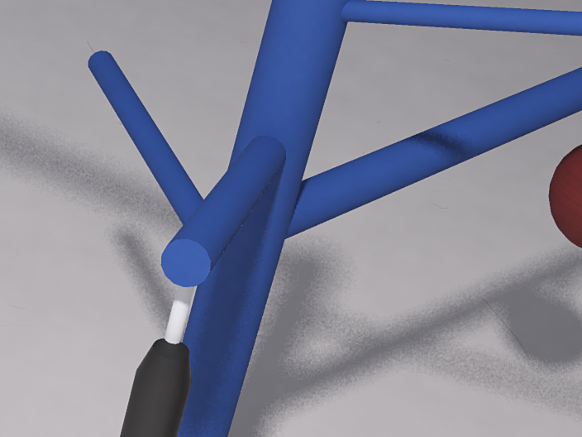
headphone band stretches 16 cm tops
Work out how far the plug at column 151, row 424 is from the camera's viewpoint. Approximately 28.3 cm.
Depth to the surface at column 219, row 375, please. The depth is 37.4 cm.
